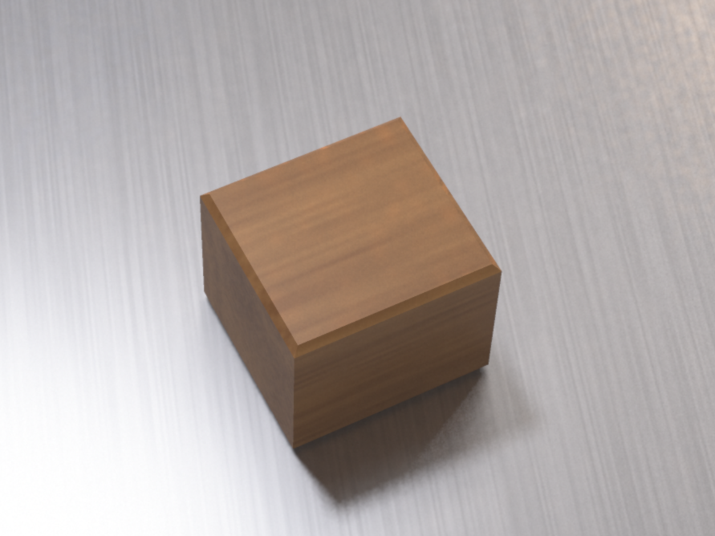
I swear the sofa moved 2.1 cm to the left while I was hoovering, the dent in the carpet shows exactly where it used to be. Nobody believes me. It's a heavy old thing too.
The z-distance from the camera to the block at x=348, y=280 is 40.6 cm.
